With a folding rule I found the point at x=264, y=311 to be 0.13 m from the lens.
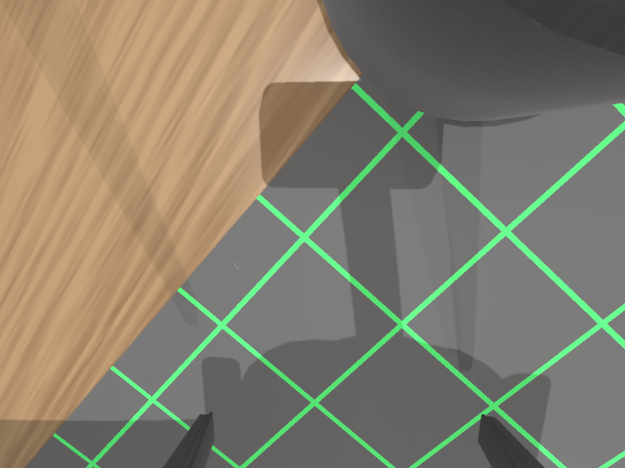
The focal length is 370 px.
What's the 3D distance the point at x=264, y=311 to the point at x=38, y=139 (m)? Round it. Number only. 0.09
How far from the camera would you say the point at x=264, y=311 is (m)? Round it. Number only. 0.13
